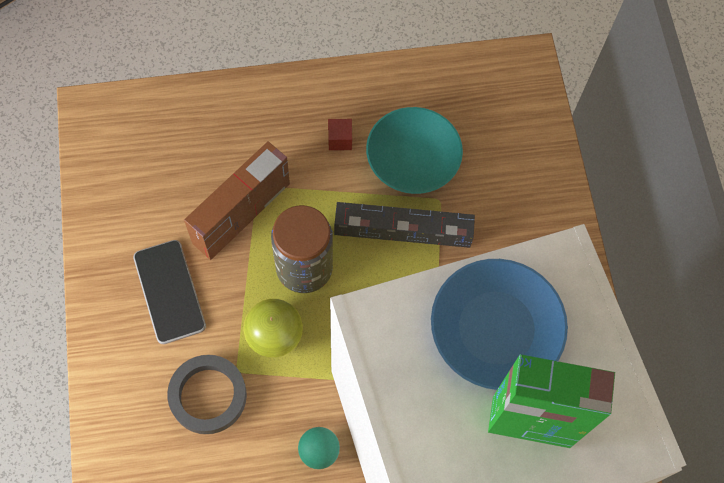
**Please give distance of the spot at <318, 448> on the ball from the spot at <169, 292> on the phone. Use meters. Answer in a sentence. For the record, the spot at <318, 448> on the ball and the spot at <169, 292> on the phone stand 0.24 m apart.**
The spot at <318, 448> on the ball and the spot at <169, 292> on the phone are 0.24 m apart.

